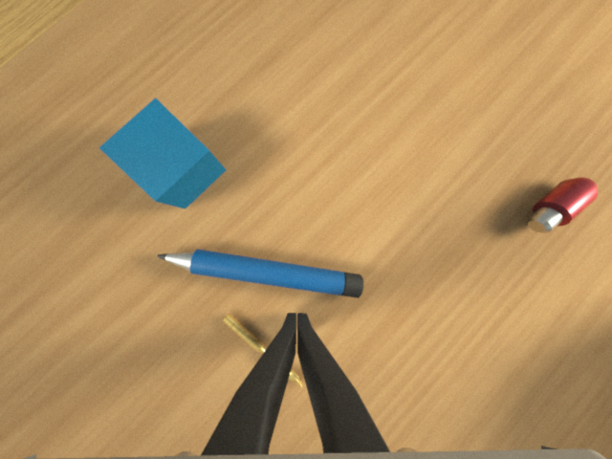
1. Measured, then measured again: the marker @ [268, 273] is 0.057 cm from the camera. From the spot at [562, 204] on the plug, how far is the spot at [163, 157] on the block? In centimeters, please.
23.4 cm
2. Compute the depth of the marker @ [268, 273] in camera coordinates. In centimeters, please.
About 13.6 cm, going by the photo. Is 0.057 cm a typo?
